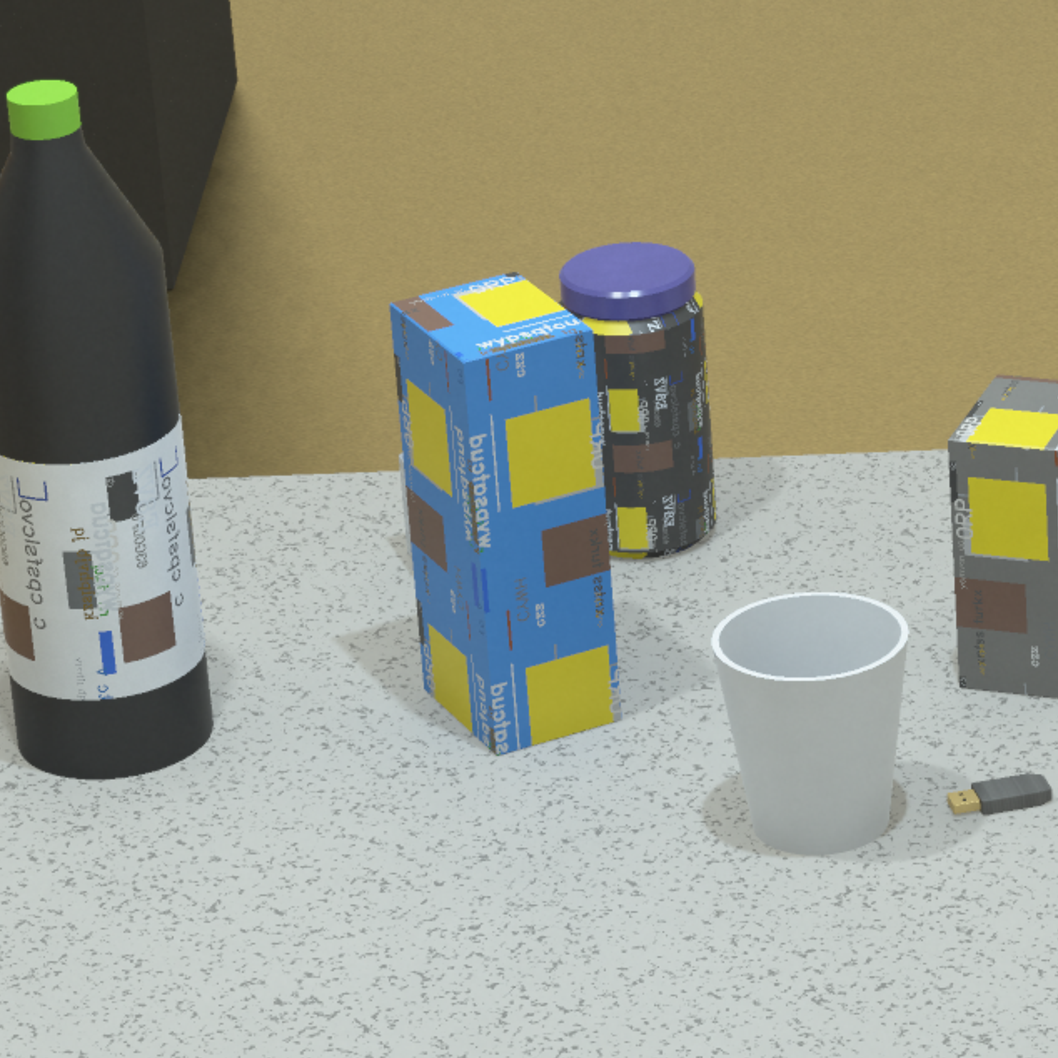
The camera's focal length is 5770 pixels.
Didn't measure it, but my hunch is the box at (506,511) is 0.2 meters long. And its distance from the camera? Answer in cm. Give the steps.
Actual size ≈ 21.0 cm
Opposite edges: (487, 280), (529, 747)
Apparent size = √((529 − 487)² + (747 − 280)²) = 469 px
Distance = focal length × actual size / apparent size = 5770 × 21.0 / 469 = 258.4 cm
